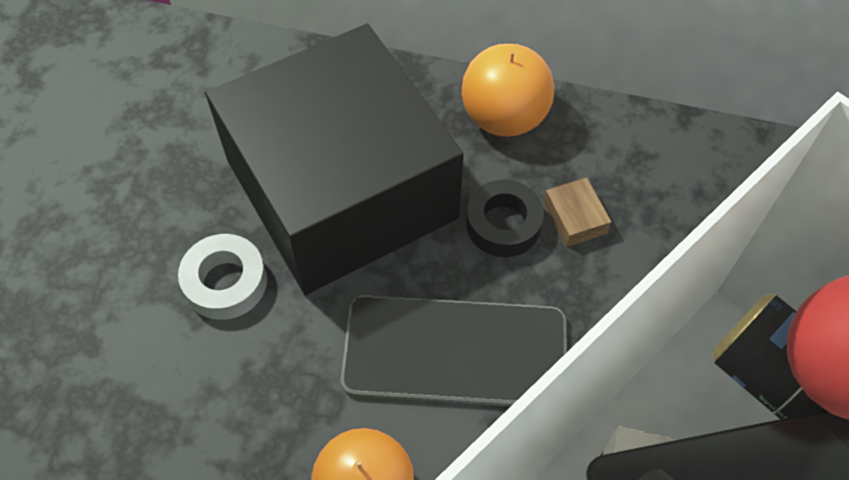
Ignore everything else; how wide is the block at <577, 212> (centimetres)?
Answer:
3.8
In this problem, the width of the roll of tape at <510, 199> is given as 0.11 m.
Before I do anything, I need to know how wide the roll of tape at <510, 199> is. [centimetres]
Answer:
11
